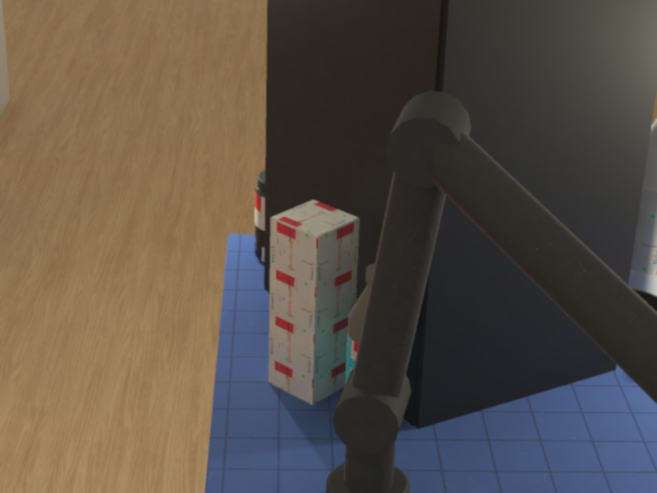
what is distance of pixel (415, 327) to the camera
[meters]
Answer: ~1.168 m
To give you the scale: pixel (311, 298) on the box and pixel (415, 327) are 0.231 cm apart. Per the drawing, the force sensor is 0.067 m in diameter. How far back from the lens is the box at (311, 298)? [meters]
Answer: ~1.378 m
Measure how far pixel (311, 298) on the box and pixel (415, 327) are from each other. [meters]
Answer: That 0.231 cm doesn't fit this picture. I'd estimate 0.231 m.
